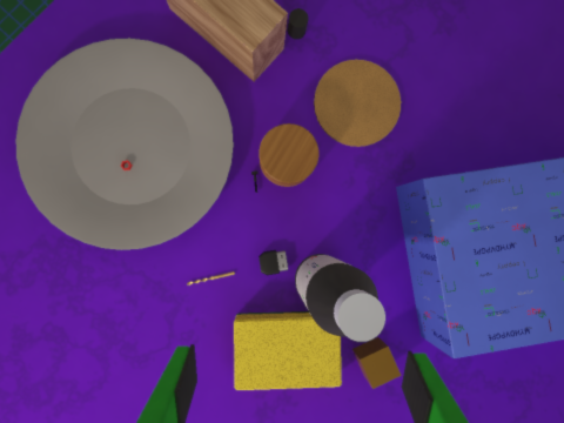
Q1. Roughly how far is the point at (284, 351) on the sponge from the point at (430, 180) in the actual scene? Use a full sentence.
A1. The straight-line distance between the point at (284, 351) on the sponge and the point at (430, 180) is 0.218 meters.

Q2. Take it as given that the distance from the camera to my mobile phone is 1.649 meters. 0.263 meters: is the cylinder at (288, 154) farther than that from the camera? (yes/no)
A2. Yes.

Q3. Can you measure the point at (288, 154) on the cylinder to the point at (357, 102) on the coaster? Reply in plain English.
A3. Straight-line distance, the point at (288, 154) on the cylinder to the point at (357, 102) on the coaster: 0.107 meters.

